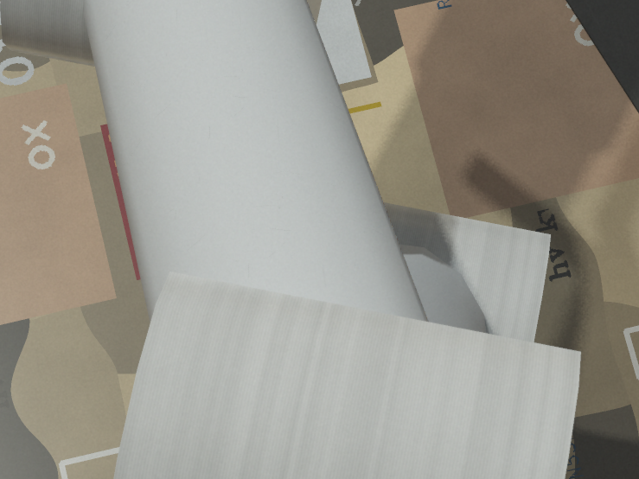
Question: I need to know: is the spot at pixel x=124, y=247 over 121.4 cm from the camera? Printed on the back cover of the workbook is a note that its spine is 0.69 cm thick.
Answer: no

